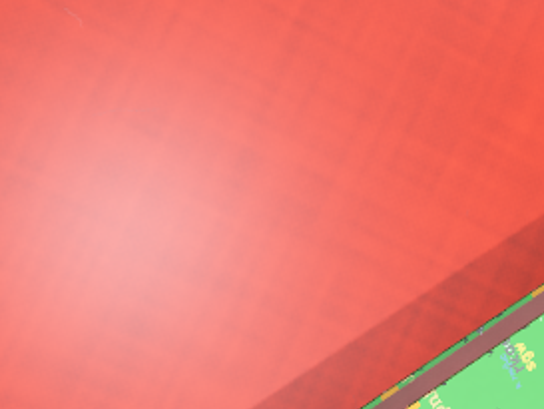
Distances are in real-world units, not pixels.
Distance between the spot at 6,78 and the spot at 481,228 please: 0.134 meters
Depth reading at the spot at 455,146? 0.246 meters
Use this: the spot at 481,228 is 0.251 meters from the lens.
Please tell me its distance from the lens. 0.251 meters
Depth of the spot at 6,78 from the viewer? 0.214 meters
